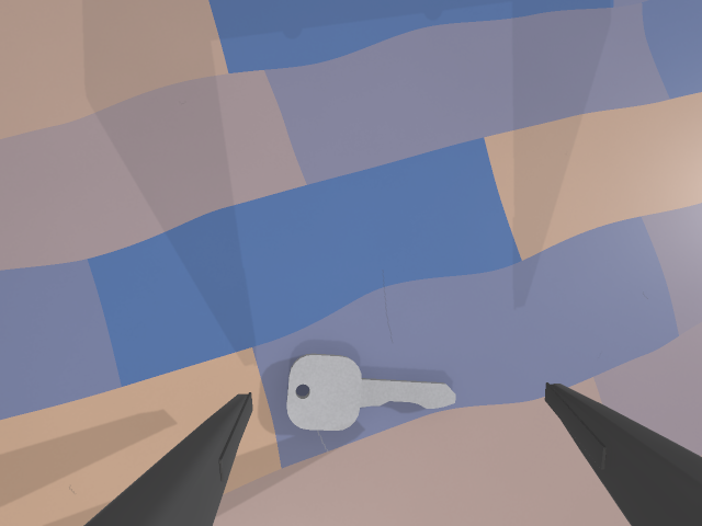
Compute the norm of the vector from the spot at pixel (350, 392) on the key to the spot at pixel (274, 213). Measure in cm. 5.6 centimetres.
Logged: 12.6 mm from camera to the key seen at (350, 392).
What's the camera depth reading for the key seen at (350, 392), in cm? Roughly 12.6 centimetres. The 12.6 mm figure must have the wrong number or unit.
